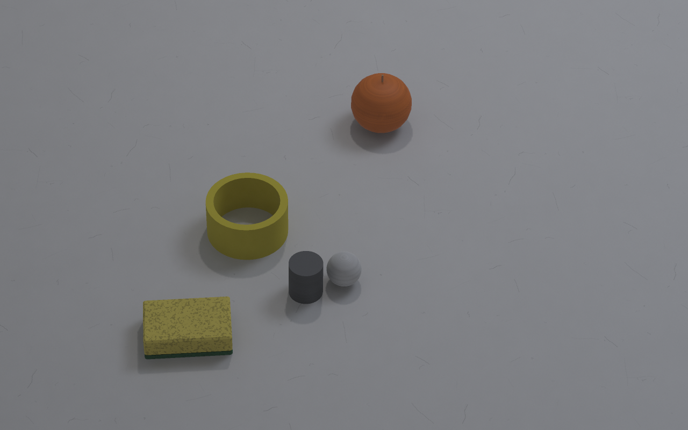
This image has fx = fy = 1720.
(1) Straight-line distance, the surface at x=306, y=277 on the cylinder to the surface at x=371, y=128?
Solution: approximately 0.9 feet
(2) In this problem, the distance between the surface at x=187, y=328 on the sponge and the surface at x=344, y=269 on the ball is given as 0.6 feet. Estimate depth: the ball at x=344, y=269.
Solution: approximately 6.1 feet
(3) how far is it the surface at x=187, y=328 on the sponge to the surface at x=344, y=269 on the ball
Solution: 0.6 feet
